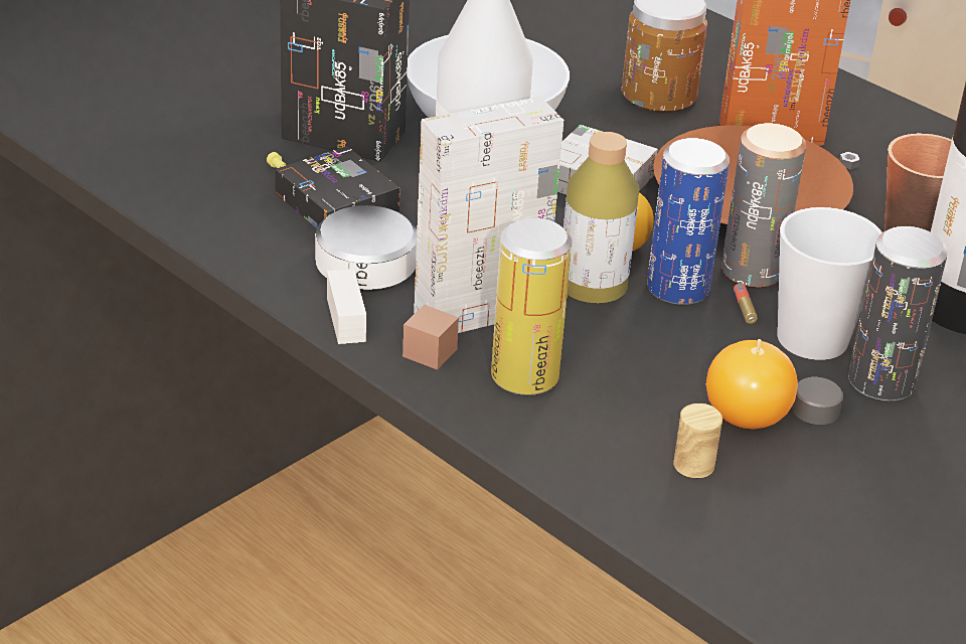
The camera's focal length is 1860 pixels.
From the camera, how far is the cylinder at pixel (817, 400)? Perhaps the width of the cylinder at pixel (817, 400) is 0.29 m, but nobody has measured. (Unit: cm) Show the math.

Real span ~ 3.4 cm
Edges: (796, 395), (840, 407)
Apparent span = sqrt((840 - 796)**2 + (407 - 395)**2) = 46 px
Distance = focal length * real span / apparent span = 1860 * 3.4 / 46 = 137.5 cm
